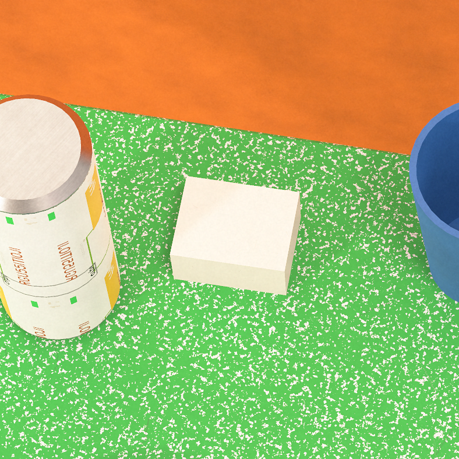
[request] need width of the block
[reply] 5.3 cm
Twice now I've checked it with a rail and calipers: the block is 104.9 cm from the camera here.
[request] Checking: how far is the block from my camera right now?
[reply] 104.9 cm
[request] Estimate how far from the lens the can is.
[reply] 94.1 cm
